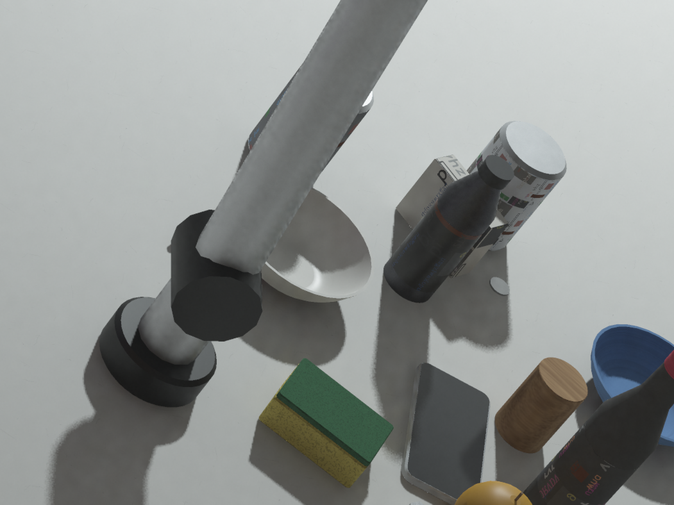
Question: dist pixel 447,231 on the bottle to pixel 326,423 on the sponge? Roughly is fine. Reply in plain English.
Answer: Roughly 1 ft.

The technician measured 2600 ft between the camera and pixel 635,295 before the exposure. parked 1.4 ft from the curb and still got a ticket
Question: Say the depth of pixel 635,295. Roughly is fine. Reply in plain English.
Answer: I think there's been a mix-up: it looks like 11 ft, not 2600 ft.

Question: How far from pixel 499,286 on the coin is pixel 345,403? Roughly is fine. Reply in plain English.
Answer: I get 1 ft.

